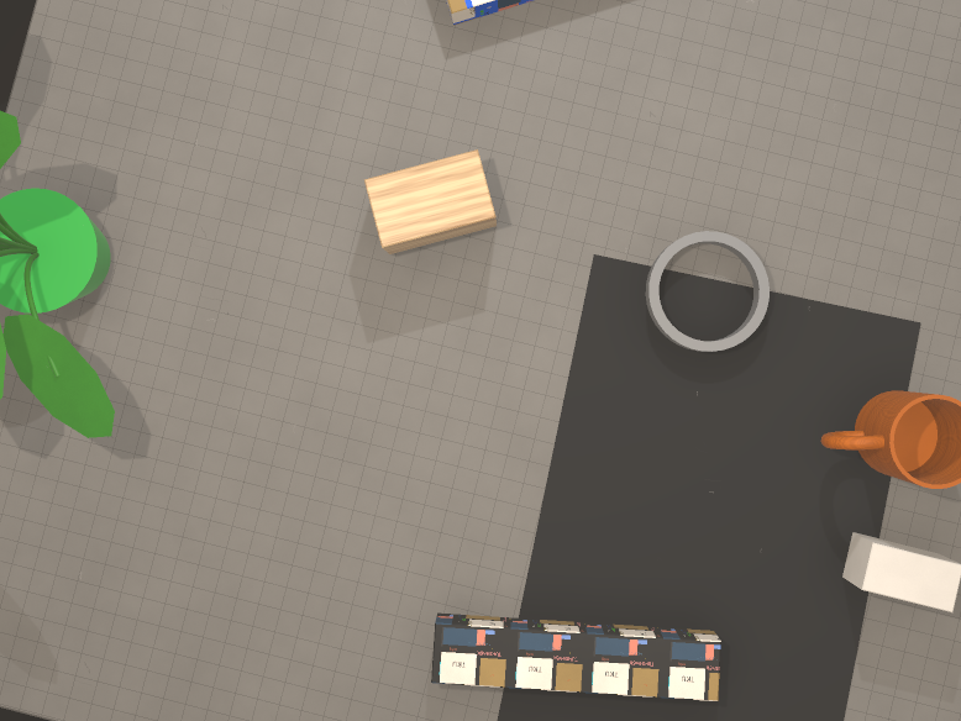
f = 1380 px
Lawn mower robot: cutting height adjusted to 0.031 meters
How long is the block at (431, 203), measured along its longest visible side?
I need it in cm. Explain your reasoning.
Distance from the camera ≈ 100.2 cm
Opposite edges: (375, 217), (487, 187)
Span in the image = √((487 - 375)² + (217 - 187)²) = 116 px
True span = distance from the camera × span in the image / focal length = 100.2 × 116 / 1380 = 8.4 cm
